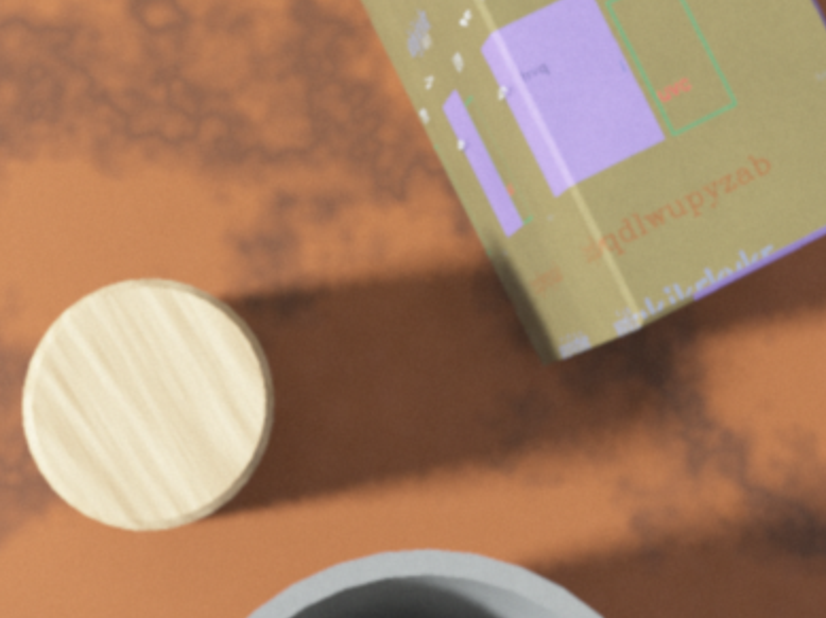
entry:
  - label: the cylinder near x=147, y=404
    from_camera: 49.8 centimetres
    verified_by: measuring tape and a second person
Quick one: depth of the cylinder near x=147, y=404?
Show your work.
Distance from the camera ≈ 49.8 cm (your figure)
There's nothing to calculate: the depth is 49.8 cm.
